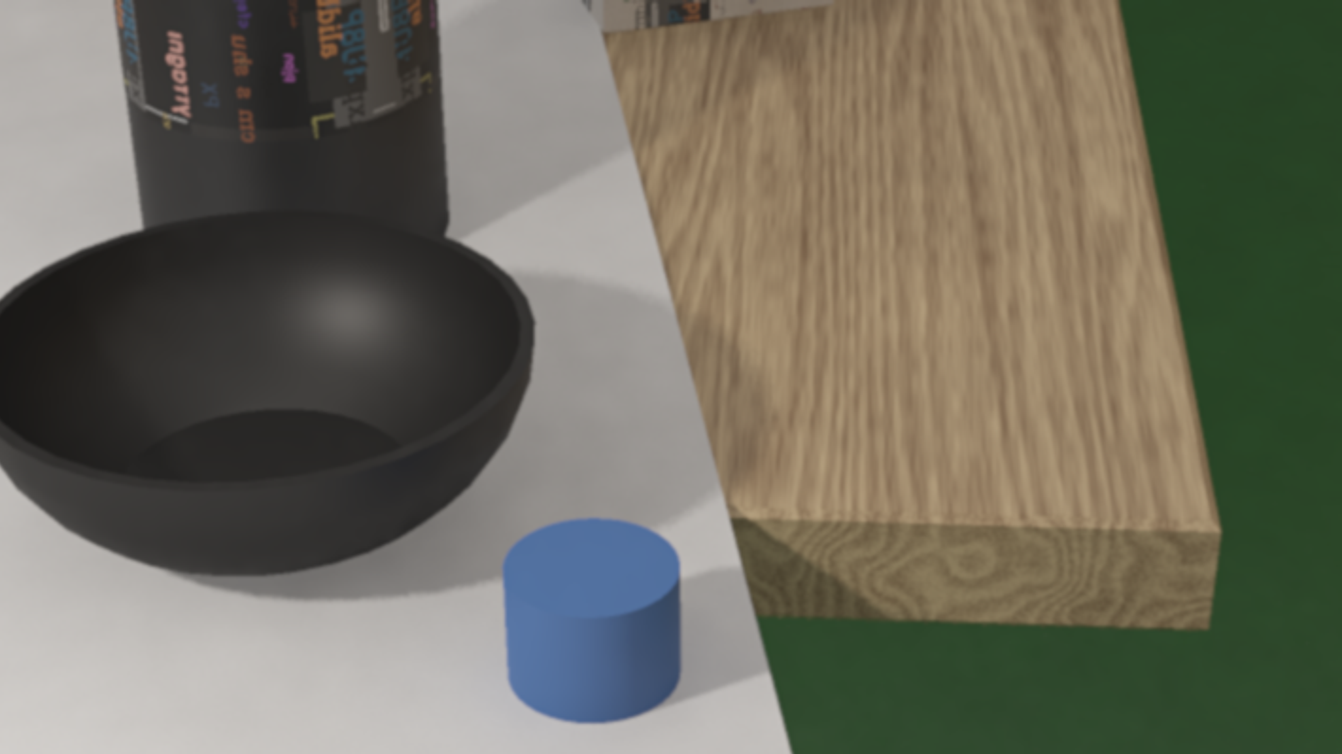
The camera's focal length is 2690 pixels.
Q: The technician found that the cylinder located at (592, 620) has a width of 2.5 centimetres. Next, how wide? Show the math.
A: Real span ≈ 2.5 cm (your figure)
So the width is 2.5 cm.
